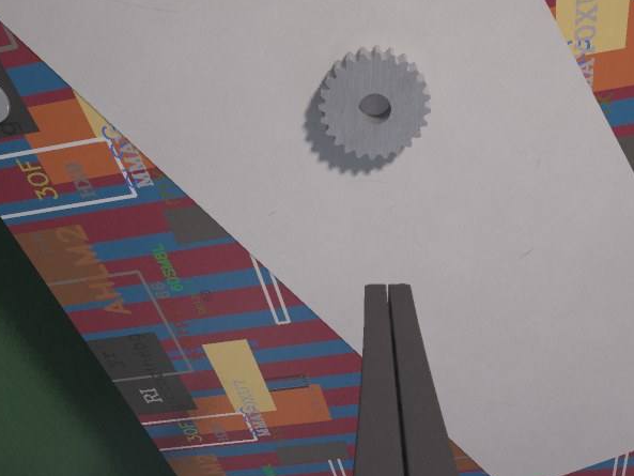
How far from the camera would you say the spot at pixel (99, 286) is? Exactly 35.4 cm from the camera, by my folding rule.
35.4 cm
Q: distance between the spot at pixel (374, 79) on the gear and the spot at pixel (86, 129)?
approximately 15.4 cm
